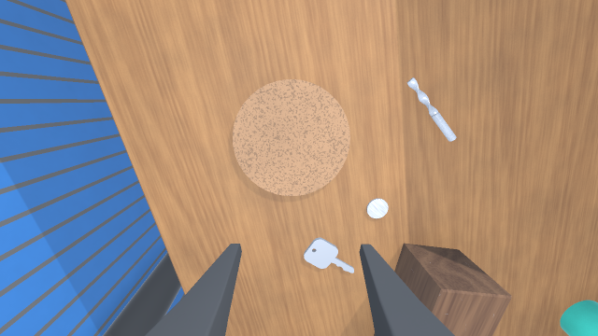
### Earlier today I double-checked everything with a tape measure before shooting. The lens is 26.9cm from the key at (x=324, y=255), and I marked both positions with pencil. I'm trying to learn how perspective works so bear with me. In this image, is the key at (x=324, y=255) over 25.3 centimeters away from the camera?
yes

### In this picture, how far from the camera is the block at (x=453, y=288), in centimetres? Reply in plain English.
The depth is 20.9 centimeters.

